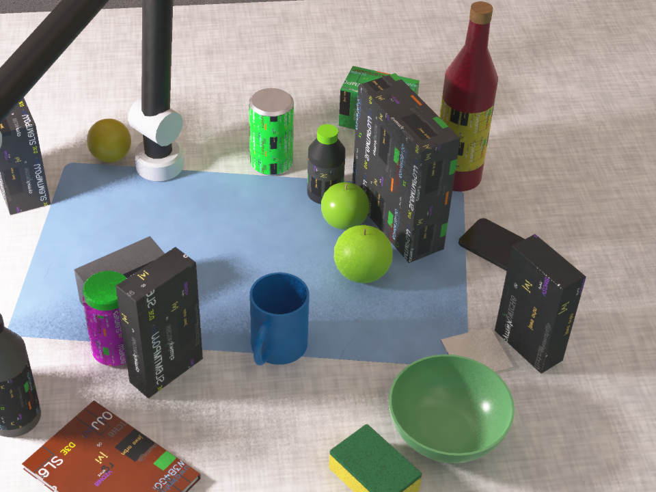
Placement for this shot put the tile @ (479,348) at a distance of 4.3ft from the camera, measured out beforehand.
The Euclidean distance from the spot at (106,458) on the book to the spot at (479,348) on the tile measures 1.4ft.
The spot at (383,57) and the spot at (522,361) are 2ft apart.
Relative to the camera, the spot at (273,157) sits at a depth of 4.9ft.
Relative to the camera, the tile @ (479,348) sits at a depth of 4.3ft.
